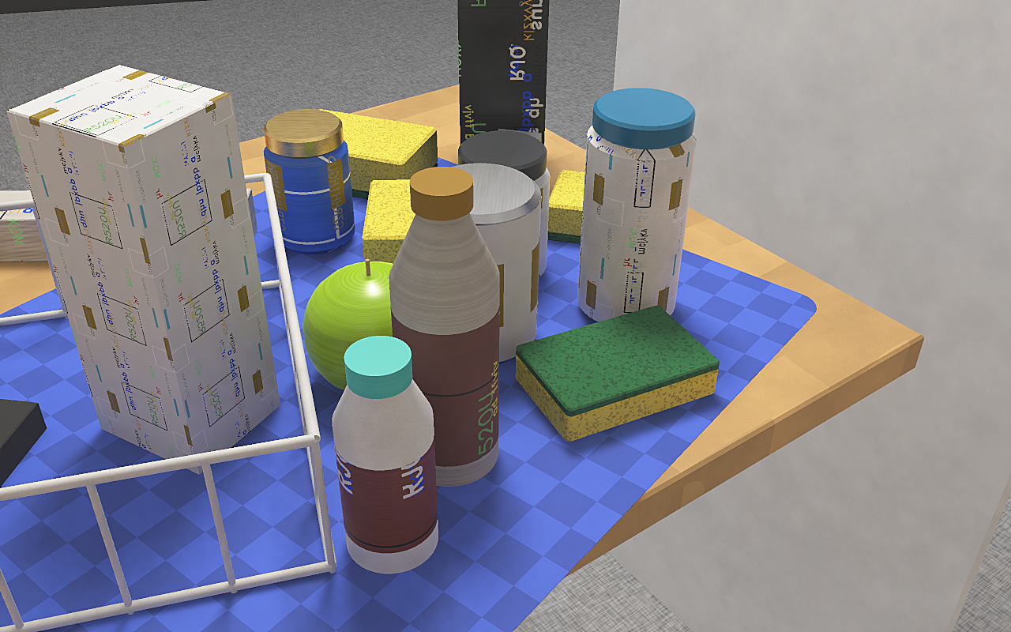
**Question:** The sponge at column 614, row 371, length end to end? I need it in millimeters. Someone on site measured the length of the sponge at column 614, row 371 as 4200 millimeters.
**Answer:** It looks closer to 110 millimeters, so I'd double-check that 4200 millimeters.

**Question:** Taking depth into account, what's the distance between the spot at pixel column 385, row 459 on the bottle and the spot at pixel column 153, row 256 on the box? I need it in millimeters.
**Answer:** 147 millimeters

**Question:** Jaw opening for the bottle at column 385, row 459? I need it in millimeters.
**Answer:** 46 millimeters

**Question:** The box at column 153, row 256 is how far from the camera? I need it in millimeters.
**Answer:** 469 millimeters

